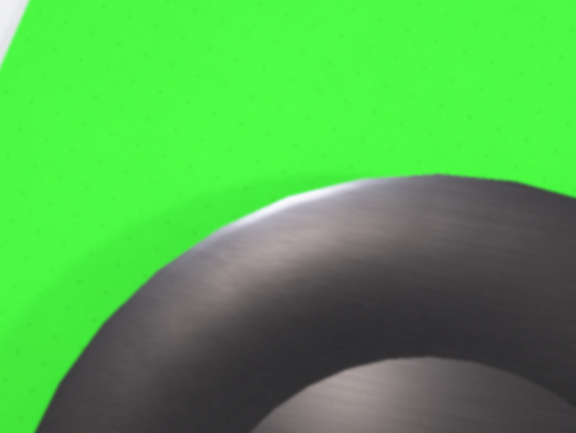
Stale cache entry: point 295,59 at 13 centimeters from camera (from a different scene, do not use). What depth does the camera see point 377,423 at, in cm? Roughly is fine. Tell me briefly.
Its depth is about 22 centimeters.

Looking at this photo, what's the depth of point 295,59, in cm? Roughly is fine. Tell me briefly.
Looks like 24 centimeters.

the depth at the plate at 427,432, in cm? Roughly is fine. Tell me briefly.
Close to 21 centimeters.

